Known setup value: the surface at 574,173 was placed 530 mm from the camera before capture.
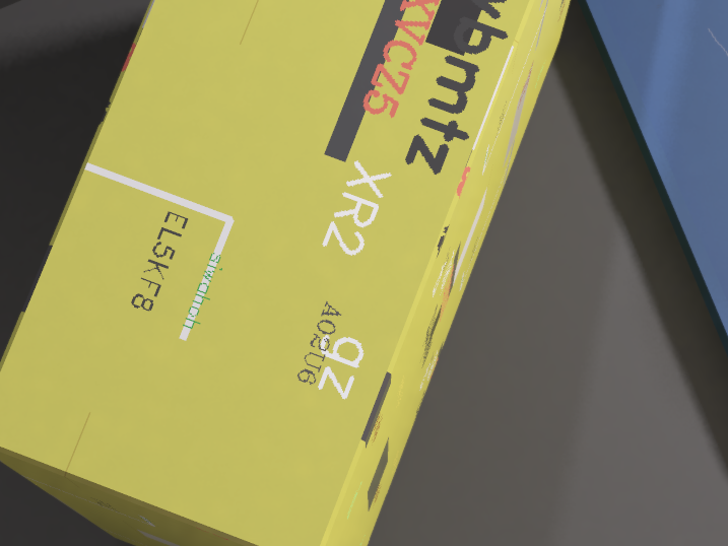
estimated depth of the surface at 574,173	530 mm.
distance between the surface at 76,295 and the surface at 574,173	219 mm.
